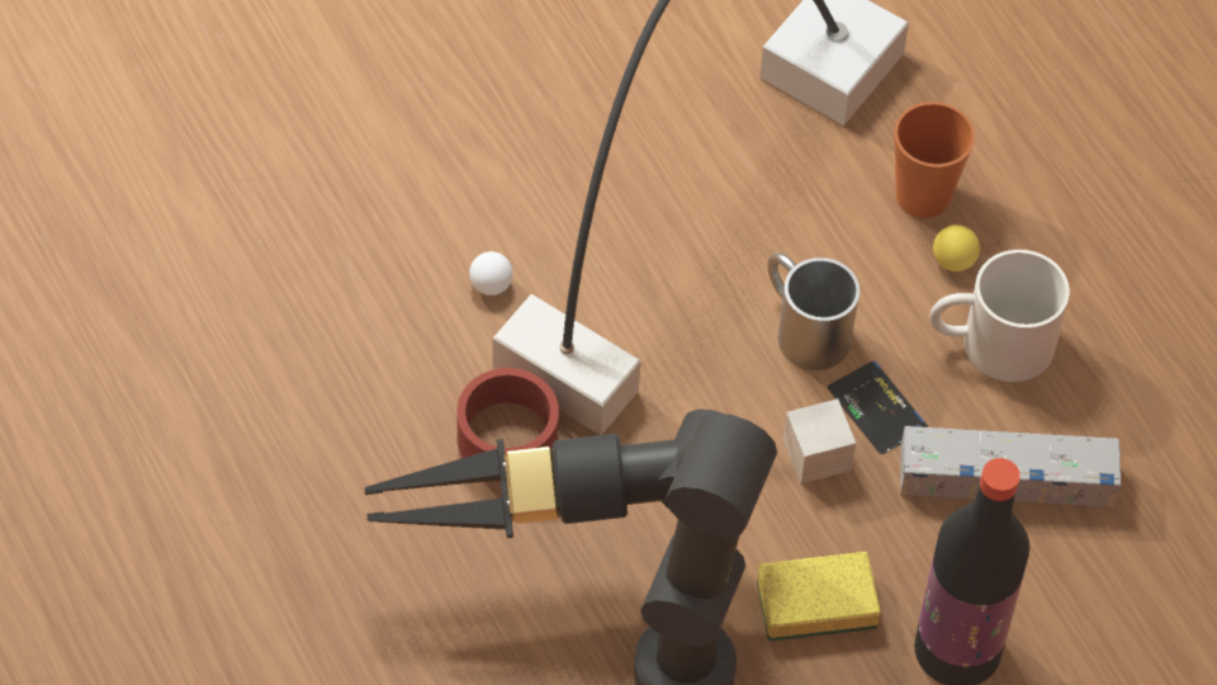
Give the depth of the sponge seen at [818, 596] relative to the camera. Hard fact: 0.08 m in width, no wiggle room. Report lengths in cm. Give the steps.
Physical span ≈ 8.0 cm (your figure)
Edges: (814, 559), (823, 634)
Span in pixels = √((823 − 814)² + (634 − 559)²) = 76 px
Focal length ≈ 3560 px
Depth = focal length × physical span ÷ span in pixels = 3560 × 8.0 ÷ 76 = 374.7 cm
